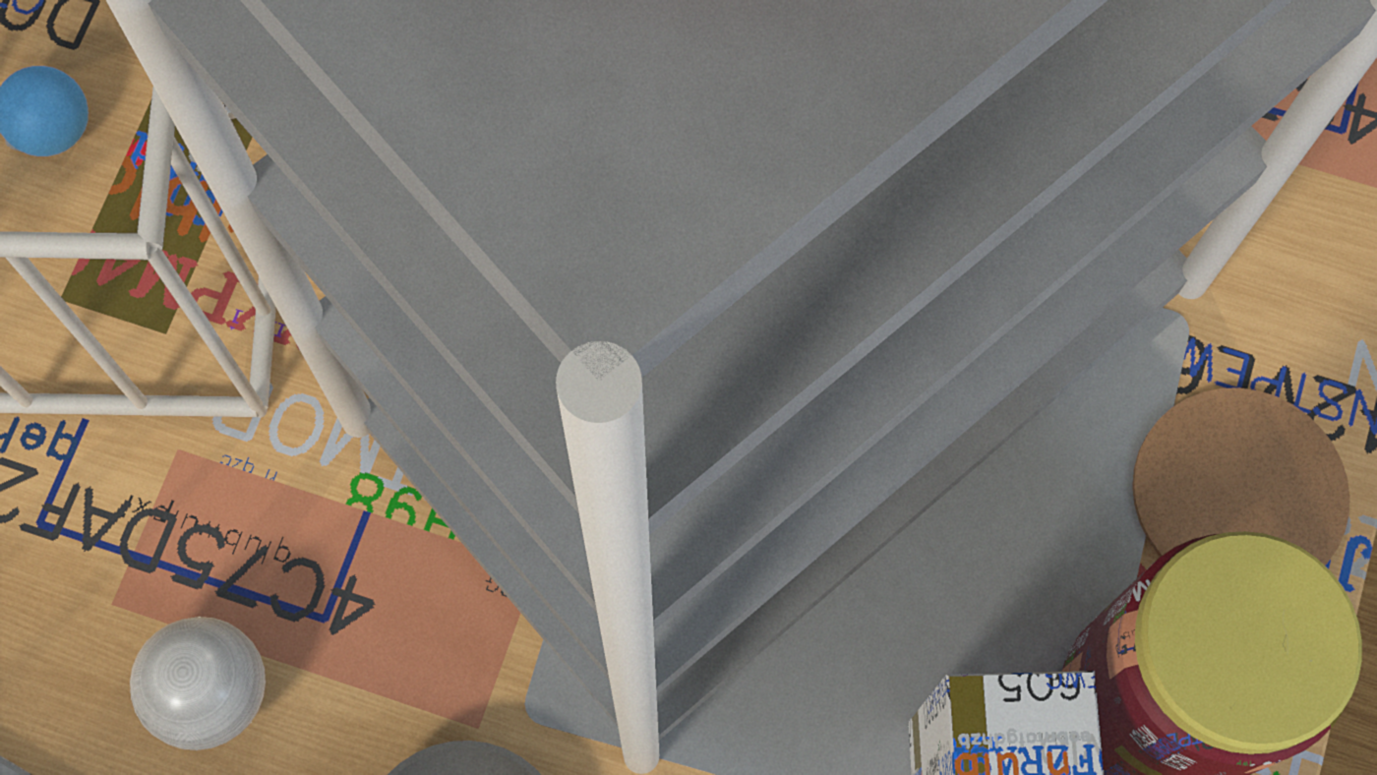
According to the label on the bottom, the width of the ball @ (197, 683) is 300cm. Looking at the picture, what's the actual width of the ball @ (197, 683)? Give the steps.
300cm can't be right, so I'll go by the picture.
Depth ≈ 84.2 cm
Edges: (149, 731), (245, 635)
Apparent size = √((245 − 149)² + (731 − 635)²) = 136 px
Focal length ≈ 1990 px
Physical size = depth × apparent size / focal length = 84.2 × 136 / 1990 = 5.8 cm
